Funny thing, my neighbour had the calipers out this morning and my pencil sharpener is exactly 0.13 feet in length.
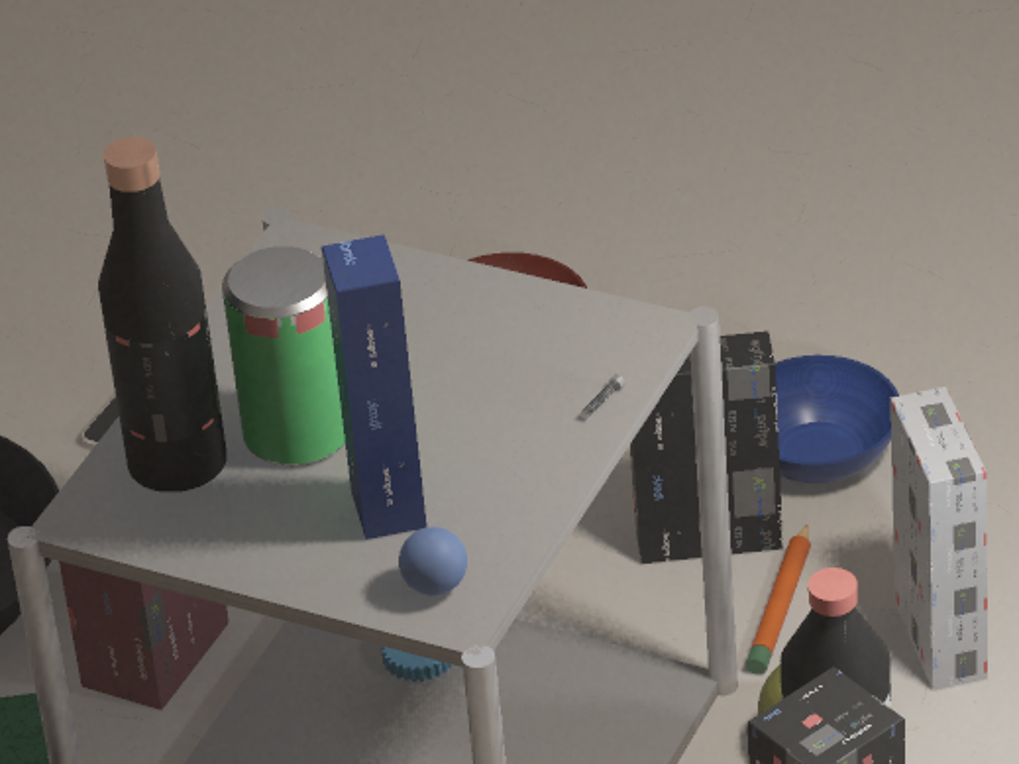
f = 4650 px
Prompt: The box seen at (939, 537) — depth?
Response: 9.8 feet

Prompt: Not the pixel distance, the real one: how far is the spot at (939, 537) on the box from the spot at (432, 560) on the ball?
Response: 1.5 feet

